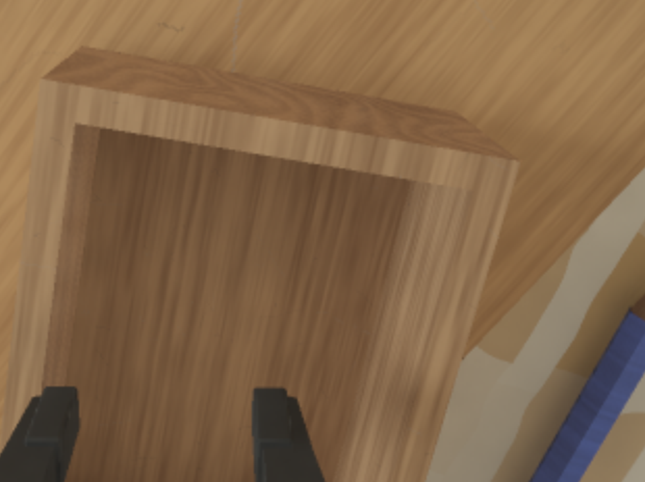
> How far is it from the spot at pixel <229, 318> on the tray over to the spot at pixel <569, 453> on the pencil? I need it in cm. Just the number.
9.2
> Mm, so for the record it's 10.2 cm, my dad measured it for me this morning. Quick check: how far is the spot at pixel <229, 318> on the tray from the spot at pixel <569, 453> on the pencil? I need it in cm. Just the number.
10.2
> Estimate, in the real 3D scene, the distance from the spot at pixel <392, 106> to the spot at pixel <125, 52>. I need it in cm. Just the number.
6.6
